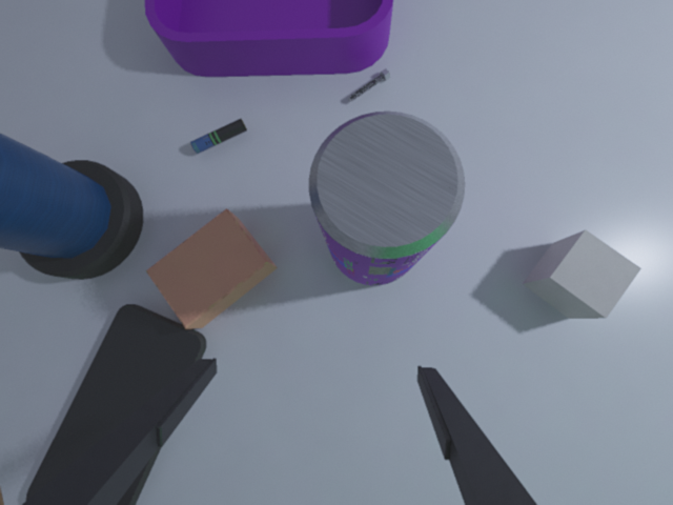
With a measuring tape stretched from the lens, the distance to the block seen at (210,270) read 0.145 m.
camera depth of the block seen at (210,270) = 0.145 m
